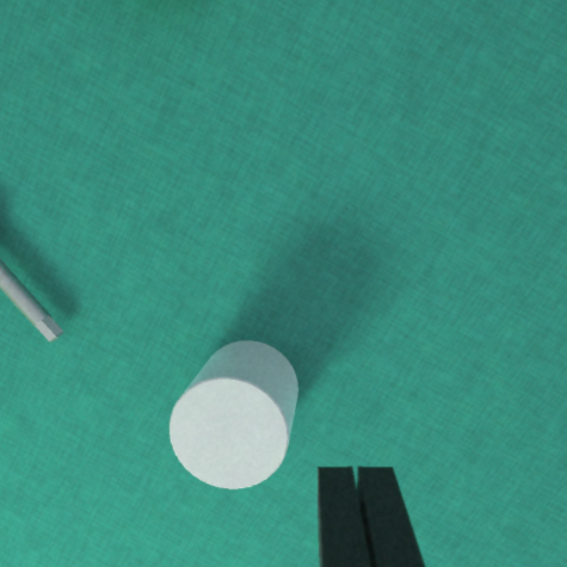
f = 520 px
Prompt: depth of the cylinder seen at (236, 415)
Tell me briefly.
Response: The camera is 19.8 cm from the cylinder seen at (236, 415).

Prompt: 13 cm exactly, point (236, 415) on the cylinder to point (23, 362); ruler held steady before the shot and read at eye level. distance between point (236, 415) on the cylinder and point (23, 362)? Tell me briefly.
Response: It comes to 13 cm.

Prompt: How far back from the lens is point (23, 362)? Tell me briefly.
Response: Depth: 26.3 cm.

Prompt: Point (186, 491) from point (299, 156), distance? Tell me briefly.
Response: It comes to 17.7 cm.

